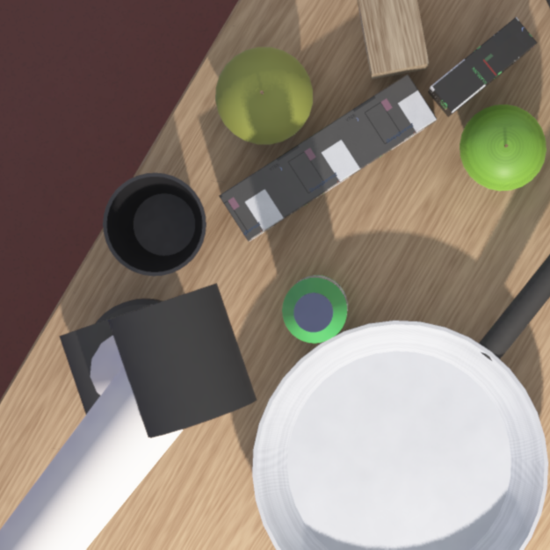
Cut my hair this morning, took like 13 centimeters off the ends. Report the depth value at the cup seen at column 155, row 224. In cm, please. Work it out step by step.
True size ≈ 8.5 cm
Edges: (103, 224), (206, 224)
Apparent size = 206 - 103 = 103 px
Focal length ≈ 2080 px
Depth = focal length * true size / apparent size = 2080 * 8.5 / 103 = 171.7 cm
